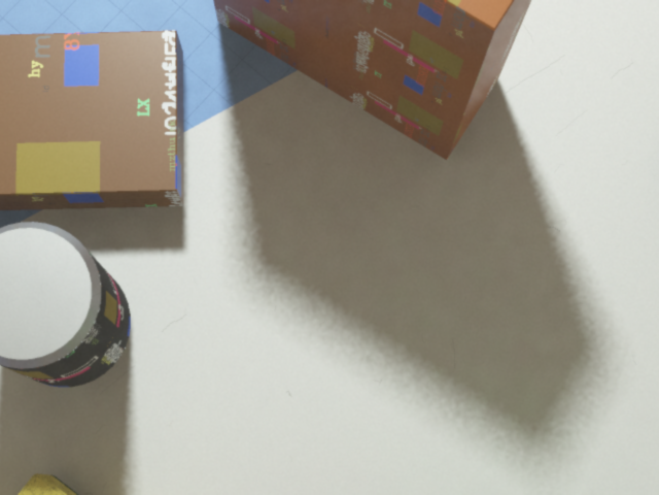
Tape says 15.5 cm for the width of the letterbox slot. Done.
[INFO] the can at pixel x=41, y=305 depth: 61.6 cm
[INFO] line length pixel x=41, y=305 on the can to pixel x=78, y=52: 17.5 cm
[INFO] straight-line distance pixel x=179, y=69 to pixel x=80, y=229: 11.1 cm
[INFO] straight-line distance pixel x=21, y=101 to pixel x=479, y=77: 26.9 cm
